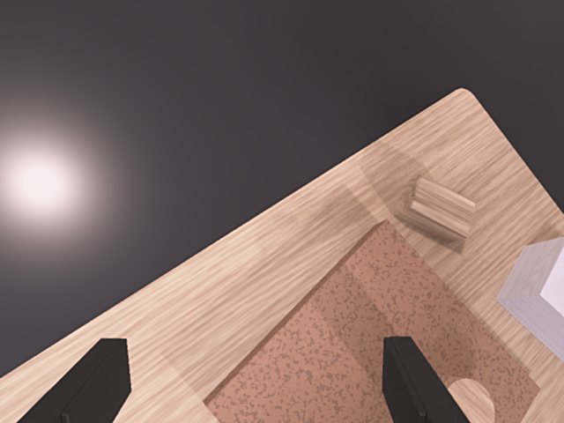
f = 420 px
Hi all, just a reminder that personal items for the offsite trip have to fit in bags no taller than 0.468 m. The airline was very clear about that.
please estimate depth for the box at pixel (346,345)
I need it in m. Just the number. 0.335
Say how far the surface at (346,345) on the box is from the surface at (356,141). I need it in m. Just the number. 0.203
